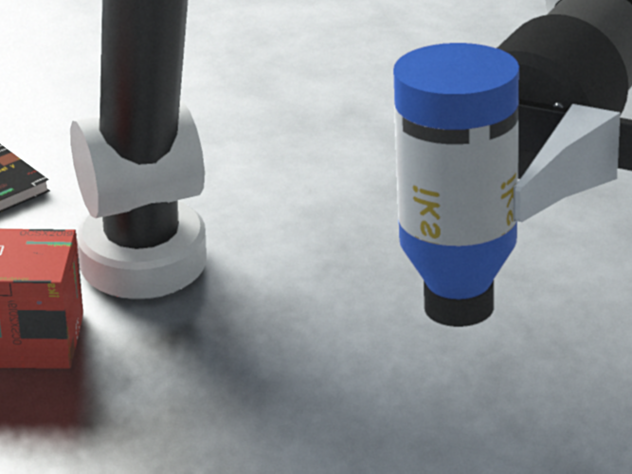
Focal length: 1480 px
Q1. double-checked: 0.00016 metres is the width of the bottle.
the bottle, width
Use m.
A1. Roughly 0.047 metres. The 0.00016 metres figure must have the wrong number or unit.

